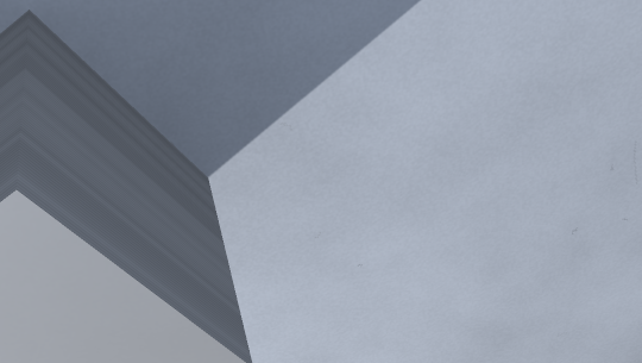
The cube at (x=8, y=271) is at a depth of 9.7 centimetres.
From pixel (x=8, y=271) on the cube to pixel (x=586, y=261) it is 14.8 centimetres.
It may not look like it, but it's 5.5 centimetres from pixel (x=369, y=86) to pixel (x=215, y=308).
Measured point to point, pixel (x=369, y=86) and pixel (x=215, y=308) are 5.5 centimetres apart.
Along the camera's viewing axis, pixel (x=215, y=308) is 12 centimetres out.
